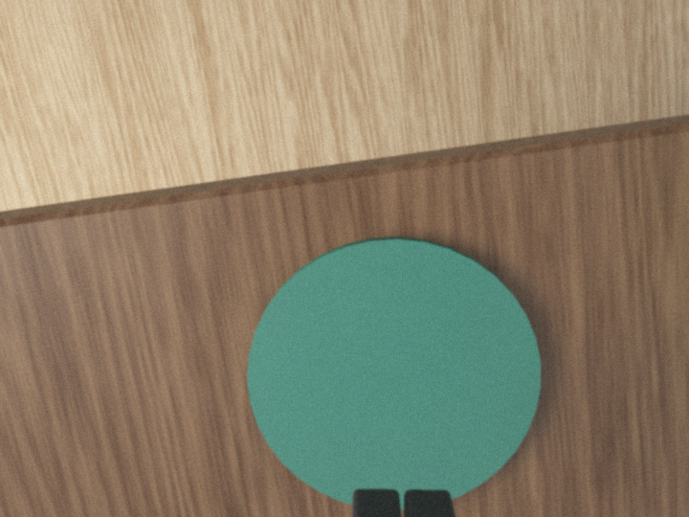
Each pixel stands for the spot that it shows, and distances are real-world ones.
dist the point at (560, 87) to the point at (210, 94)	53.1 centimeters
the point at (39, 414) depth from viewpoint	20 centimeters
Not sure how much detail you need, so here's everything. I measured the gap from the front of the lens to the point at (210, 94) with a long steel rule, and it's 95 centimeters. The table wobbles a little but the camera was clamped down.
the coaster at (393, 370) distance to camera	18.2 centimeters
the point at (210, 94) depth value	95 centimeters
